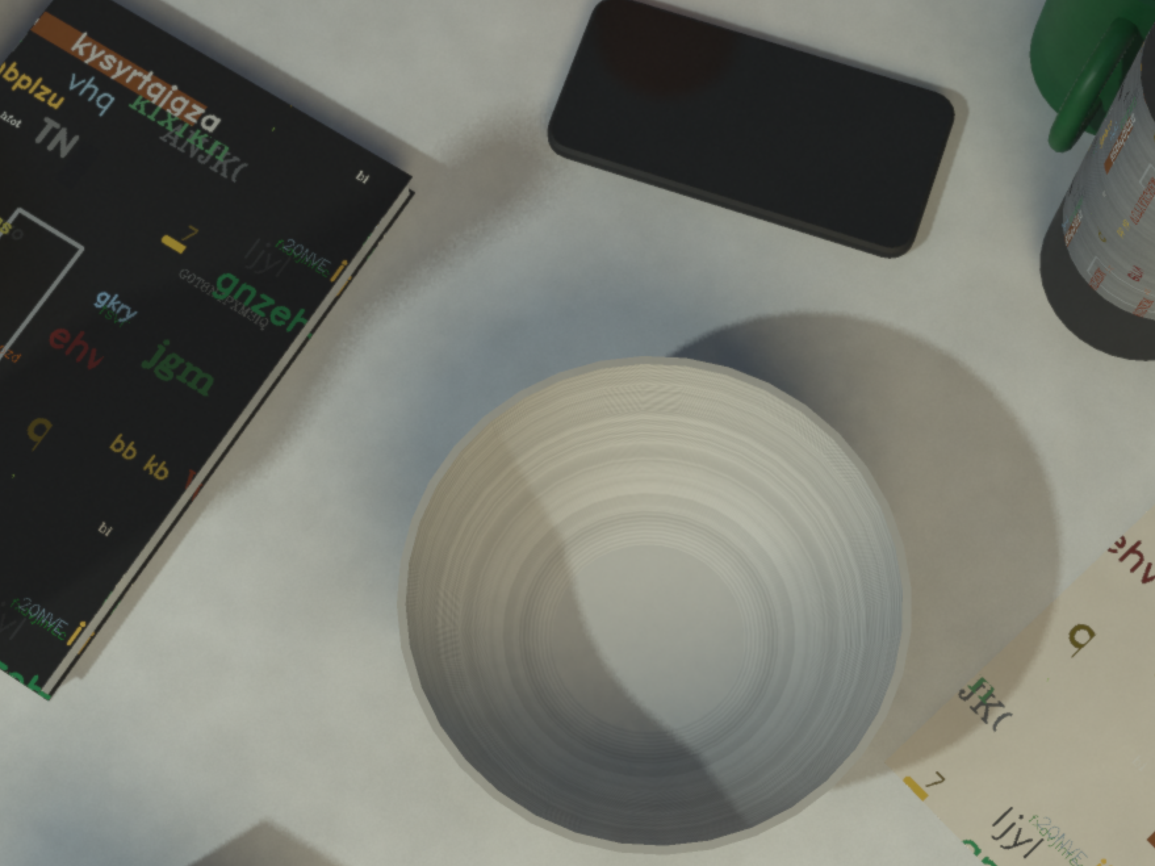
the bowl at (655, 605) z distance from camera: 75 centimetres
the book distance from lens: 78 centimetres
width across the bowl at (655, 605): 17 centimetres
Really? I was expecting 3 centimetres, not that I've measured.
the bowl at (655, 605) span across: 17 centimetres
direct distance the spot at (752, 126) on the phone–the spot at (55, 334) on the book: 28 centimetres
